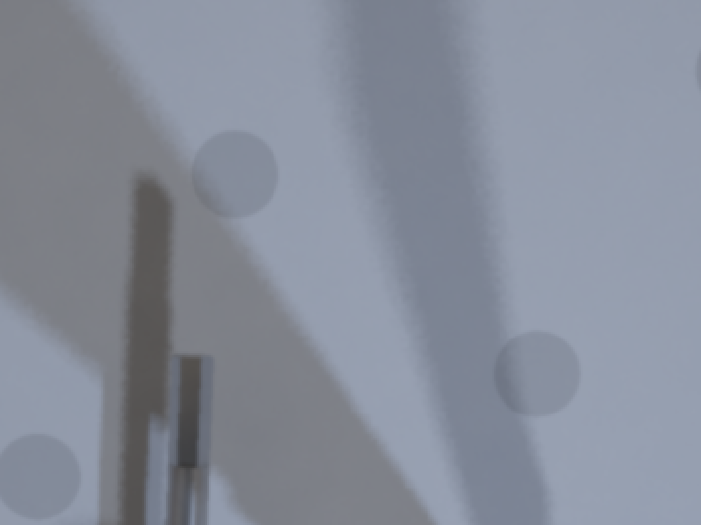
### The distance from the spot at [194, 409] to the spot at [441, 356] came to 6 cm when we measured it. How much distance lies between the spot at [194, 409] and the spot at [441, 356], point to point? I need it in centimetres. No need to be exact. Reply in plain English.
Straight-line distance, the spot at [194, 409] to the spot at [441, 356]: 6 cm.

